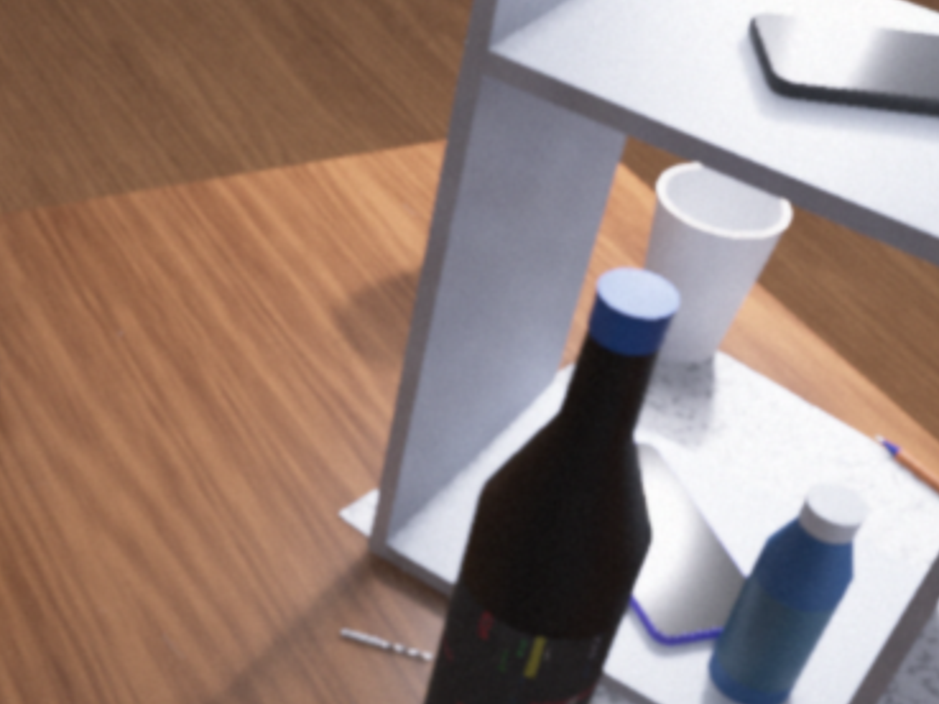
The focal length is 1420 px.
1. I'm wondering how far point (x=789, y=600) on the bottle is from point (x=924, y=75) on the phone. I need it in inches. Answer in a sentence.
That's roughly 9.9 inches.
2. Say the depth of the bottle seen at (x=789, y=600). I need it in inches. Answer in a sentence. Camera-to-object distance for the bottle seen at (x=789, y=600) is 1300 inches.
About 27.9 inches, going by the photo. Is 1300 inches a typo?
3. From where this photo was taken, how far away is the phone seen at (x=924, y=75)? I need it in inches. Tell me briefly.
About 24.4 inches.
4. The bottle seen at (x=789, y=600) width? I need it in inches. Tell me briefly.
Looks like 1.8 inches.
